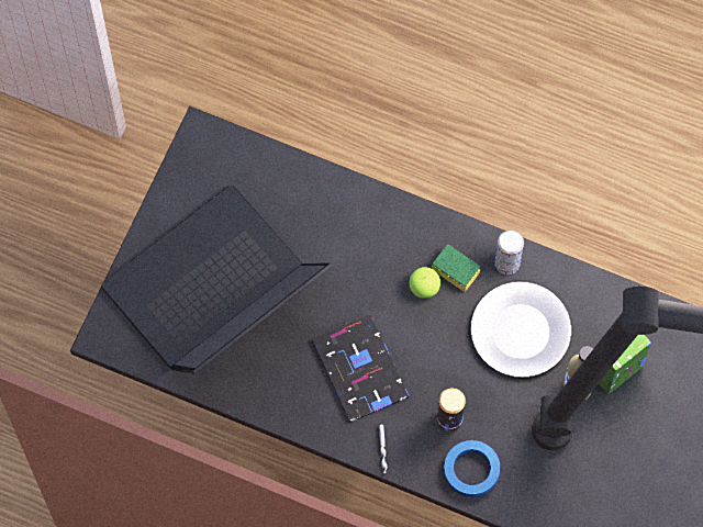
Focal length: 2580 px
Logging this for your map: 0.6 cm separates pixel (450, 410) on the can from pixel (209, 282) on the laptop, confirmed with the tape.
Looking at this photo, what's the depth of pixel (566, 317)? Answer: 5.4 m.
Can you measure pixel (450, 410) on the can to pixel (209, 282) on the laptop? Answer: Roughly 0.6 m. The 0.6 cm figure must have the wrong number or unit.
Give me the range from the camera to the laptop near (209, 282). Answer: 5.4 m or so.
